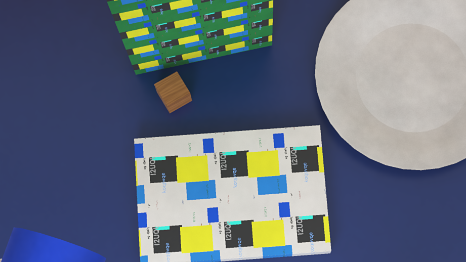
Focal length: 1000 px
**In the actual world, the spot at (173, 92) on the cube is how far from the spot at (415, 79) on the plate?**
Roughly 33 centimetres.

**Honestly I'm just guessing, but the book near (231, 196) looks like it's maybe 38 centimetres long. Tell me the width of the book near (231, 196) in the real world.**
The book near (231, 196): about 17 centimetres.

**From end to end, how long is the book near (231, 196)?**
24 centimetres, roughly.

